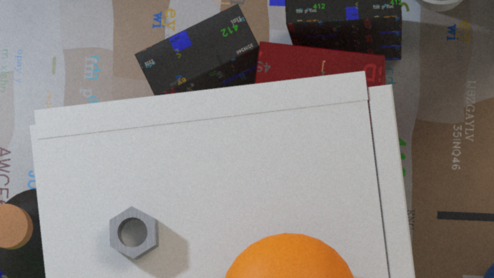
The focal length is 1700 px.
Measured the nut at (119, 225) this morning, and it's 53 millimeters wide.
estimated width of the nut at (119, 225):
53 millimeters
